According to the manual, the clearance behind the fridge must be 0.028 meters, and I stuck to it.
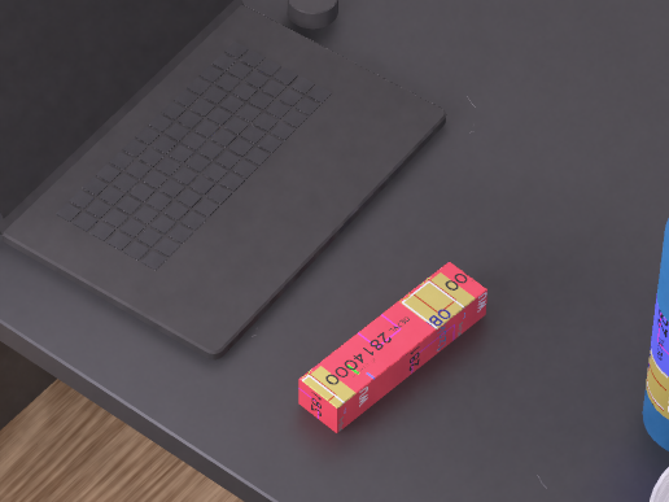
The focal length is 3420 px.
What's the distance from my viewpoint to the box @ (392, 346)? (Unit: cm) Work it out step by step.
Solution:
Actual size ≈ 5.4 cm
Opposite edges: (373, 322), (413, 372)
Size in the image = √((413 - 373)² + (372 - 322)²) = 64 px
Depth = focal length × actual size / size in the image = 3420 × 5.4 / 64 = 288.6 cm
